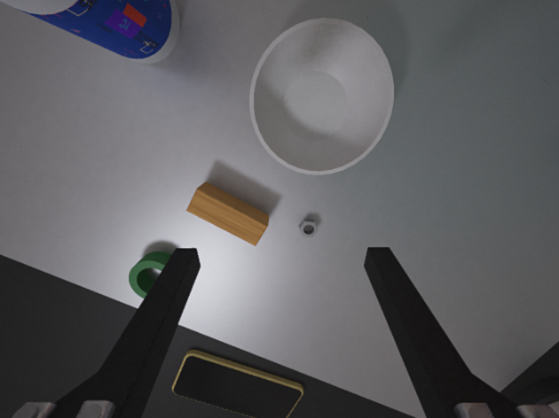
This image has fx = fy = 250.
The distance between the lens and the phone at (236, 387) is 30.6 centimeters.
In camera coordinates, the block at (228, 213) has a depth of 21.1 centimeters.
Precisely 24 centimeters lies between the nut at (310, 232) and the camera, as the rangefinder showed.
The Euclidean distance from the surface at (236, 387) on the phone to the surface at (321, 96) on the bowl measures 34.1 centimeters.
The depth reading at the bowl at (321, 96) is 20.2 centimeters.
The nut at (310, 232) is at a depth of 24 centimeters.
